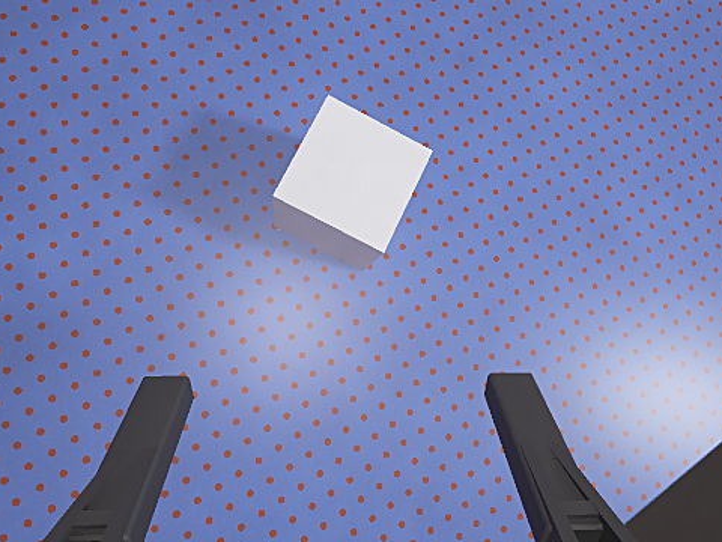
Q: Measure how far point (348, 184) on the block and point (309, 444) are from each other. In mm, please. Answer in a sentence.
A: The Euclidean distance from point (348, 184) on the block to point (309, 444) measures 100 millimeters.
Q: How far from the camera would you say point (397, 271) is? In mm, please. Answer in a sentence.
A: The camera sees point (397, 271) at a depth of 203 millimeters.
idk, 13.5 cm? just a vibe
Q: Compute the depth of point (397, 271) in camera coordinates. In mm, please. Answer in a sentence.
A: The camera is separated from point (397, 271) by 203 millimeters.
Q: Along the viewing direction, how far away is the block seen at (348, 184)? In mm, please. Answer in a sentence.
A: The block seen at (348, 184) sits 163 millimeters from the camera.
